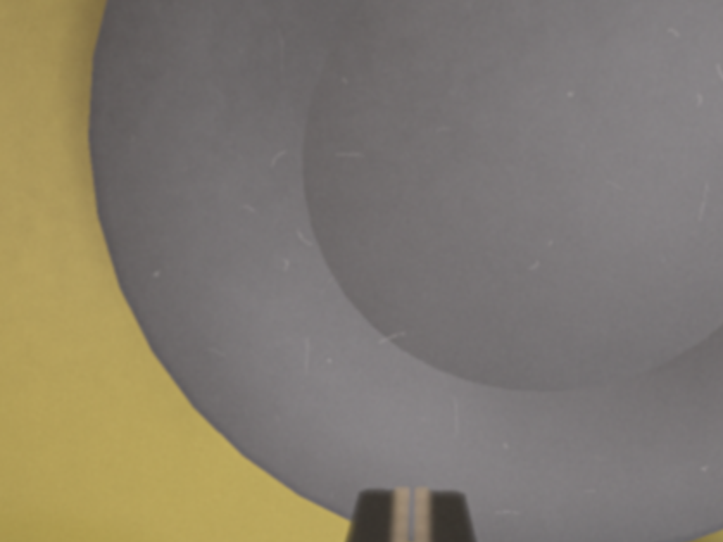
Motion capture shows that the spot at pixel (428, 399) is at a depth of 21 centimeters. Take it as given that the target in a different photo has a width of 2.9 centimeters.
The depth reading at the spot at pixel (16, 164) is 20 centimeters.
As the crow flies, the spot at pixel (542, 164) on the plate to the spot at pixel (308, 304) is 6 centimeters.
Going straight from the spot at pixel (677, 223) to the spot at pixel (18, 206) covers 16 centimeters.
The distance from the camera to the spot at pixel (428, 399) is 21 centimeters.
